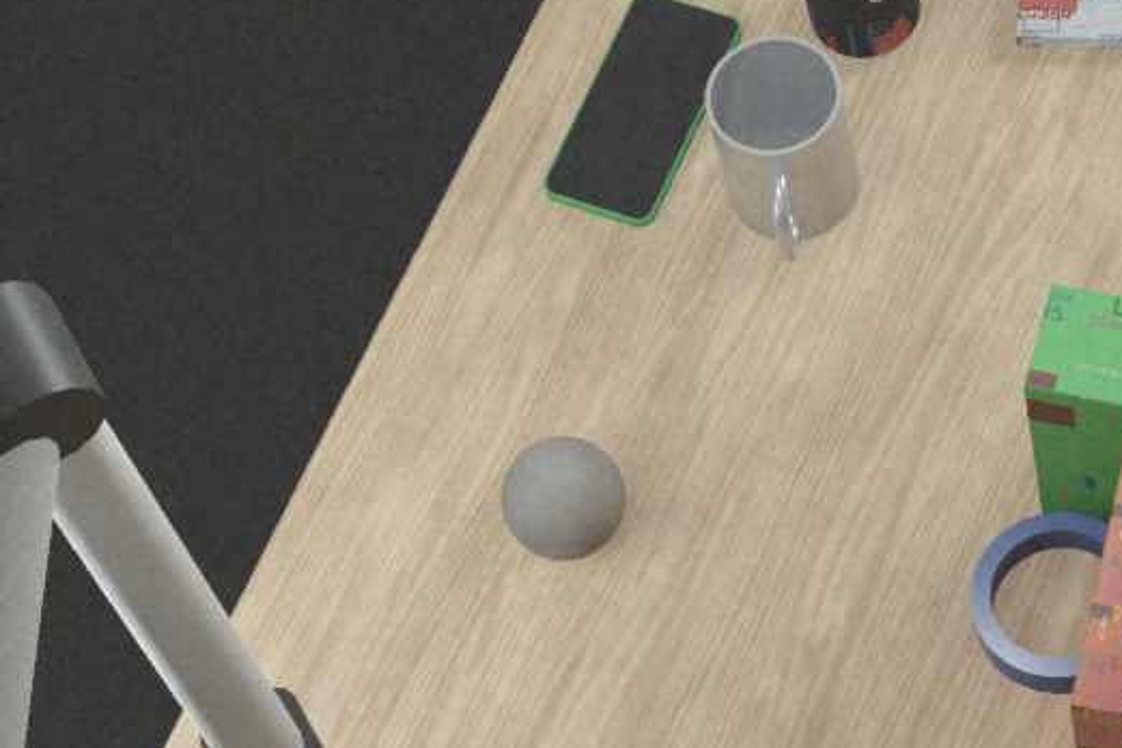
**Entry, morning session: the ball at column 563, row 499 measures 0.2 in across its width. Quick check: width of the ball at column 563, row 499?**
Roughly 0.2 feet. The 0.2 in figure must have the wrong number or unit.

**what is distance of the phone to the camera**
8.3 feet.

